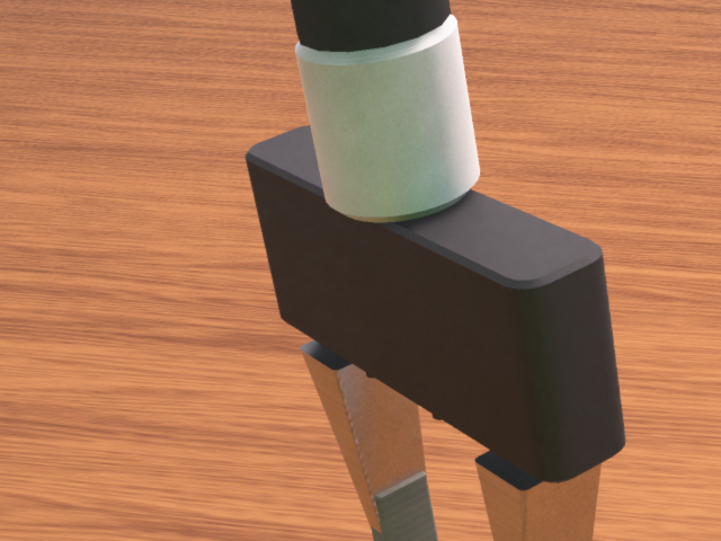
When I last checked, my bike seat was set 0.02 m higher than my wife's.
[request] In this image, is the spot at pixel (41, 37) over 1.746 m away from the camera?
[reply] Yes.
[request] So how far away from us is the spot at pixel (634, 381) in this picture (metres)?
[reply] 1.377 m.
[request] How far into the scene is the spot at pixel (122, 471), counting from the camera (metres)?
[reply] 1.256 m.
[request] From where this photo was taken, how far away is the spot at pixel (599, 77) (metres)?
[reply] 2.082 m.
